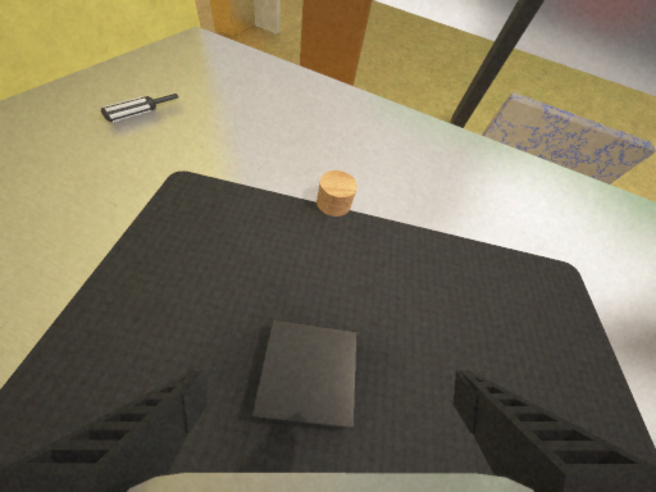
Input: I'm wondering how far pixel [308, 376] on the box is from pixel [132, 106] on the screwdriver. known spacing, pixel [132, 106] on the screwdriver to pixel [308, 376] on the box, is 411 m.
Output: That 411 m doesn't fit this picture. I'd estimate 411 mm.
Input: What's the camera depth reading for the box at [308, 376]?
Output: about 200 mm
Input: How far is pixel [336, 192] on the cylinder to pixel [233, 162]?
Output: about 153 mm
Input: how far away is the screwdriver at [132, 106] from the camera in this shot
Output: about 352 mm
